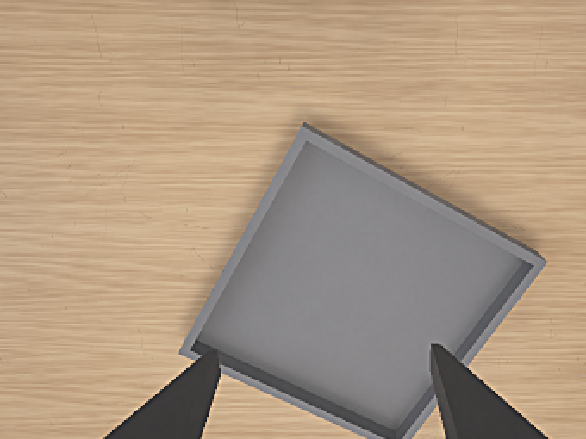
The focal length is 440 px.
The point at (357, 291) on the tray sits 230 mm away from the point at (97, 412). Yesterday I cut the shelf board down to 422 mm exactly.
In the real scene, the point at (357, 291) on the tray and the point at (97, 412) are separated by 230 mm, point to point.
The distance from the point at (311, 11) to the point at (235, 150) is 99 mm.
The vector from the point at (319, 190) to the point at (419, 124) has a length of 77 mm.
